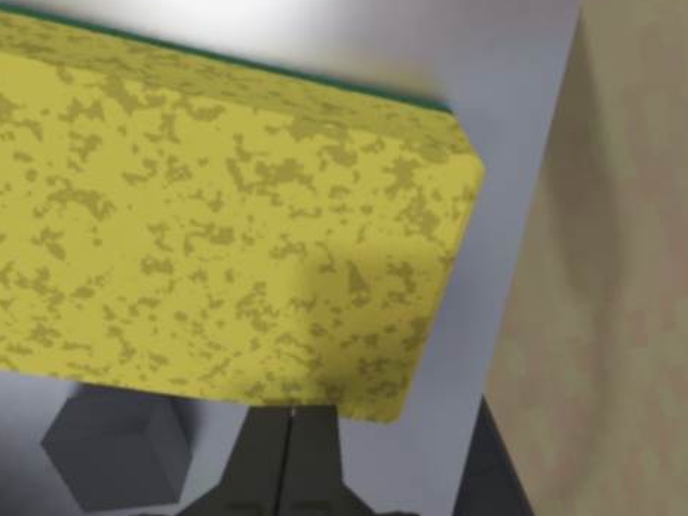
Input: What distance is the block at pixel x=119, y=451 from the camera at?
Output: 16.4 cm
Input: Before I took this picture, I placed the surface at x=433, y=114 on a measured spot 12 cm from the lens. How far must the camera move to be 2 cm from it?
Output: 10 cm
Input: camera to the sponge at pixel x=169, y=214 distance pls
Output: 10.4 cm
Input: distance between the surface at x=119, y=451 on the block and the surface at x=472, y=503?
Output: 12.6 cm
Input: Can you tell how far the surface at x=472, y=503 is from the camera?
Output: 20.3 cm
